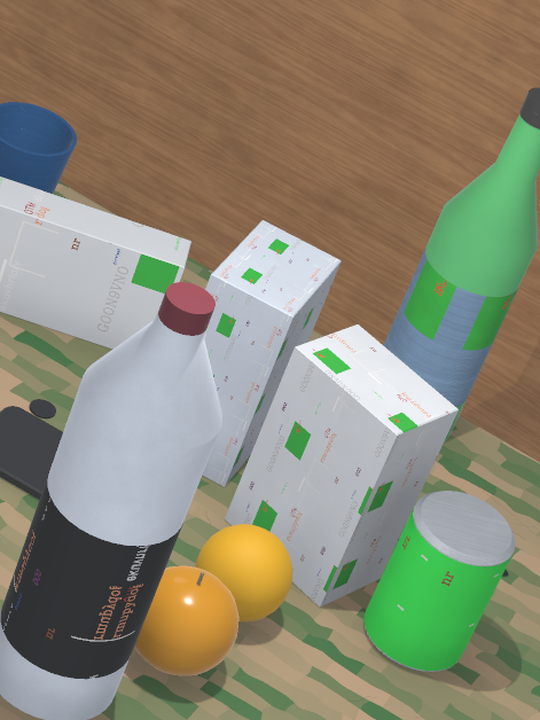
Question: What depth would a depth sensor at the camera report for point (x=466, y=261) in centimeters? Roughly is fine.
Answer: 188

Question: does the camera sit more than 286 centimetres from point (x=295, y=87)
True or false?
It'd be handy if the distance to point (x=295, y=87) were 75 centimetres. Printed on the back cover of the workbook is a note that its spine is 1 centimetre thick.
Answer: false

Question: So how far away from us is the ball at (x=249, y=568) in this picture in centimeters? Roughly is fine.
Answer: 171

